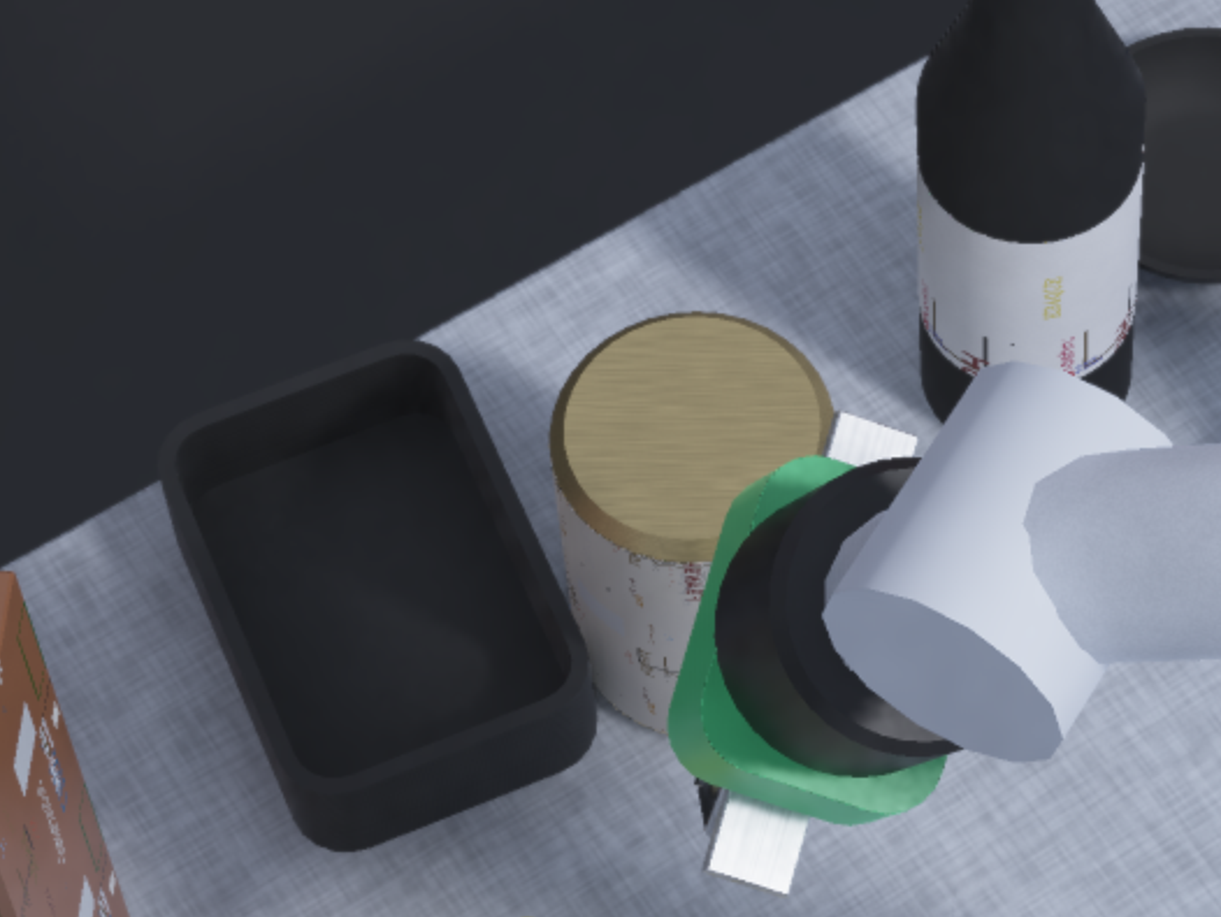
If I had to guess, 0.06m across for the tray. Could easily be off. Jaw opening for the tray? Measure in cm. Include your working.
Depth ≈ 138.8 cm
Edge pixels: (225, 657), (533, 528)
Size in the image = √((533 - 225)² + (657 - 528)²) = 334 px
Focal length ≈ 5180 px
Physical size = depth · size in the image / focal length = 138.8 · 334 / 5180 = 8.9 cm
